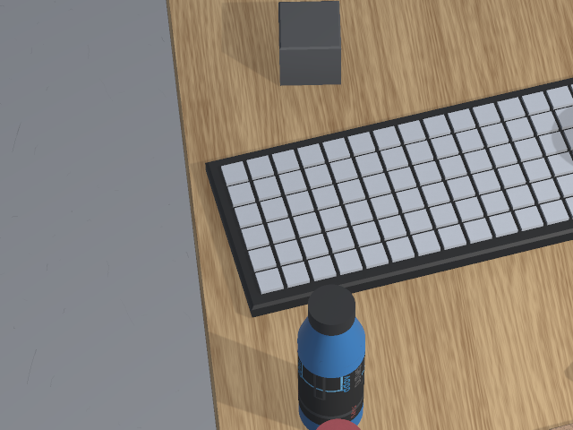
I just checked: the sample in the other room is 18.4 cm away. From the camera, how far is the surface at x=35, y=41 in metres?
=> 2.86
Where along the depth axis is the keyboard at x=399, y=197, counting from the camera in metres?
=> 1.58
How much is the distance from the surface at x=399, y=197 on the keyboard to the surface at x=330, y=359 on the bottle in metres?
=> 0.21
